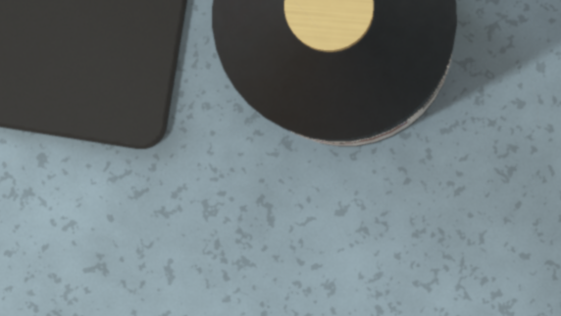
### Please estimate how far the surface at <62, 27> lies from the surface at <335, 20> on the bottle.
Around 0.33 metres, point to point.

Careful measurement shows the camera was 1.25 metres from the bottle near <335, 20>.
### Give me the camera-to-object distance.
The answer is 1.25 metres.

